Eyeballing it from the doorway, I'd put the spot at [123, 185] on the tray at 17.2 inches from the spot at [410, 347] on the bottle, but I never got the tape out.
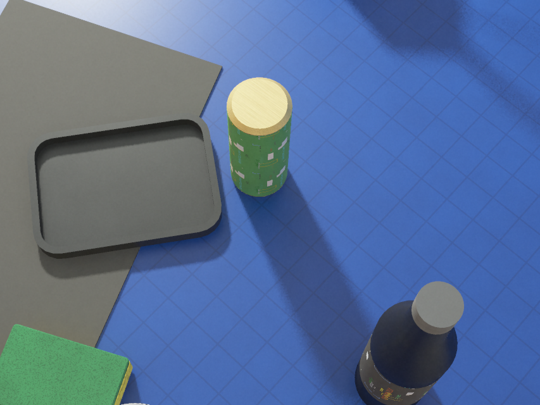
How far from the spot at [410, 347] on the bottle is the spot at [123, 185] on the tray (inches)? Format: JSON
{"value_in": 13.5}
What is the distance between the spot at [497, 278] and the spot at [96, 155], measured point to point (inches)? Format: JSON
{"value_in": 15.2}
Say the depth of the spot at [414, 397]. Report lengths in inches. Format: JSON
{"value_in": 27.6}
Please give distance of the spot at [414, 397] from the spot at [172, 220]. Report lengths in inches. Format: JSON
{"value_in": 10.7}
